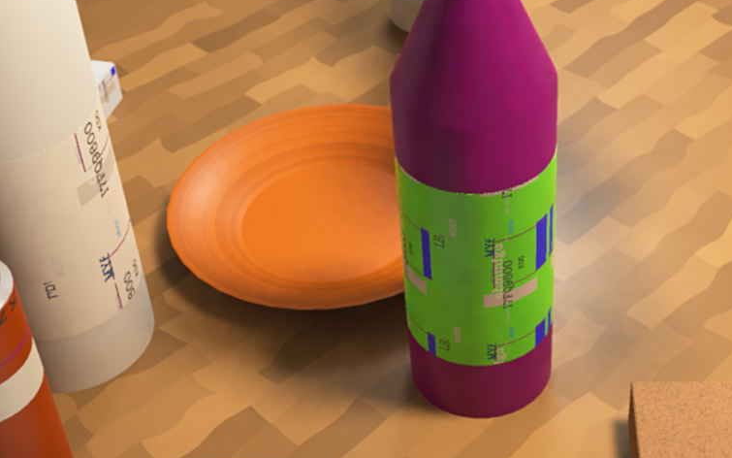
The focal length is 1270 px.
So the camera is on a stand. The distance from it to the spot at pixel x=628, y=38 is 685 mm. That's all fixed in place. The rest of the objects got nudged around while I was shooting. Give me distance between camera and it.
685 mm
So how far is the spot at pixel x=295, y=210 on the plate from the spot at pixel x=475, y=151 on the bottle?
196 mm
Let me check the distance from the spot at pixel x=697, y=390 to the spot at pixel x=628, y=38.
278 mm
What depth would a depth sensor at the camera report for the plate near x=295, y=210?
590 mm
